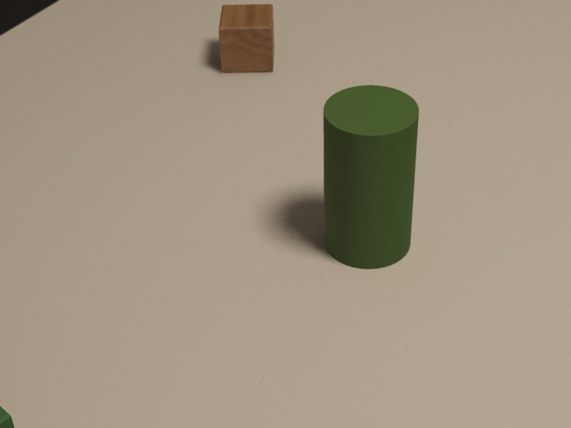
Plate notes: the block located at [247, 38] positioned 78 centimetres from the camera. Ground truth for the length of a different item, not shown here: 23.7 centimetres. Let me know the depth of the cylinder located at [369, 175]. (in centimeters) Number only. 56.6
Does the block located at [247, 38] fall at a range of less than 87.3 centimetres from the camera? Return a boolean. True
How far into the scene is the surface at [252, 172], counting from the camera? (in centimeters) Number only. 69.2
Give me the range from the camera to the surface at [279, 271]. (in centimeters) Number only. 61
